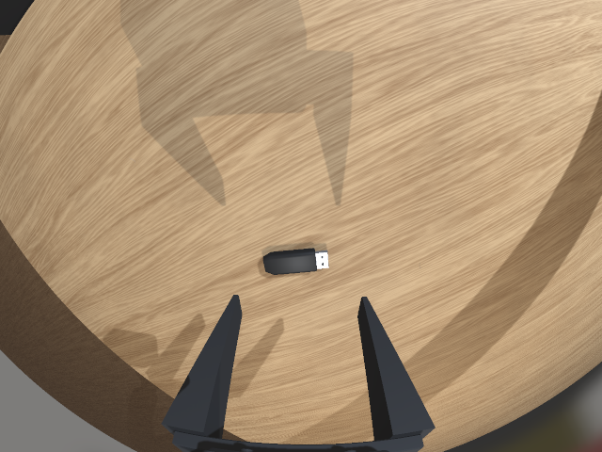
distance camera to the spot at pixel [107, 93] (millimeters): 148
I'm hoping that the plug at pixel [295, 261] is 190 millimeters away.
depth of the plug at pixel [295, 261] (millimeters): 201
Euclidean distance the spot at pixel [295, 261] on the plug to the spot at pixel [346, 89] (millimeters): 120
